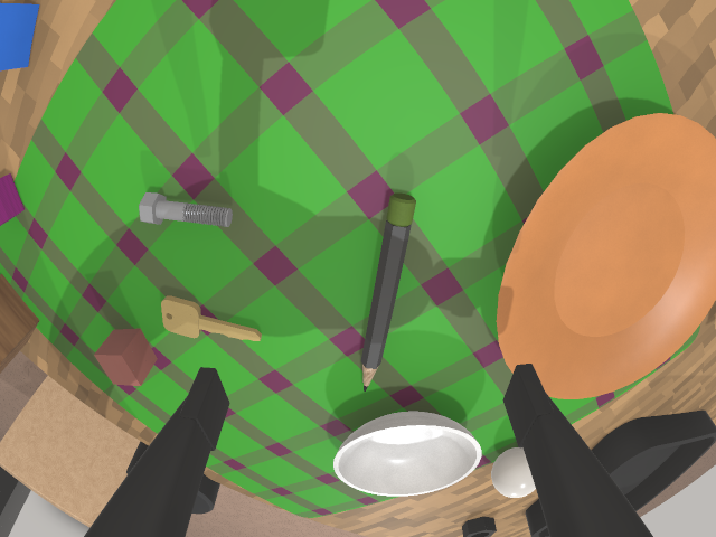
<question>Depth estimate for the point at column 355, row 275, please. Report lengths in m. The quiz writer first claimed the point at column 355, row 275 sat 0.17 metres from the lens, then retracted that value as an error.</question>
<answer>I'd say 0.156 metres.</answer>
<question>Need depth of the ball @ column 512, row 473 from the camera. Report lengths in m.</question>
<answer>Maybe 0.199 metres.</answer>
